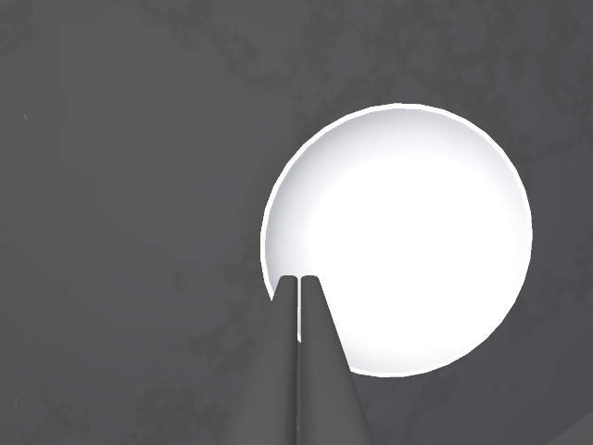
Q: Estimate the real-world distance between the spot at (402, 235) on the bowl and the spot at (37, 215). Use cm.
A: It comes to 27.8 cm.
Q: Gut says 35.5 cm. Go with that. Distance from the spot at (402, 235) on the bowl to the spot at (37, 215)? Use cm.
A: Looks like 27.8 cm.
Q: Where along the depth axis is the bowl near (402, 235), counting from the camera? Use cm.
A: 26 cm, roughly.
